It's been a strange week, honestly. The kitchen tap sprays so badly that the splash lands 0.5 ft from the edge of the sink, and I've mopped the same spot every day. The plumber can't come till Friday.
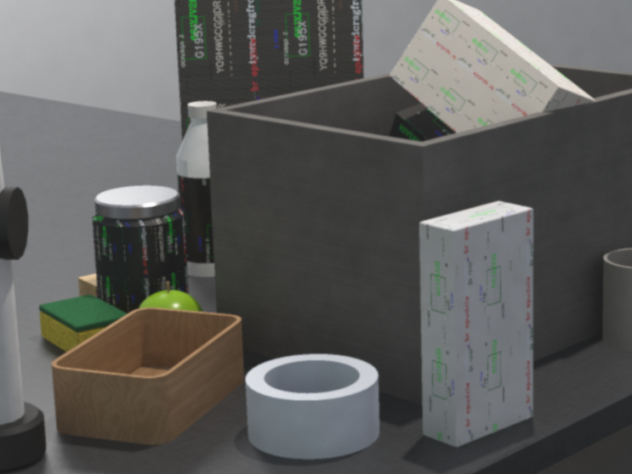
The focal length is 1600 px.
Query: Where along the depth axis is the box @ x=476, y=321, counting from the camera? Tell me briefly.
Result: Close to 4 ft.
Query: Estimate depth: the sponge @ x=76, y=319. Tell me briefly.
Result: Somewhere near 4.8 ft.
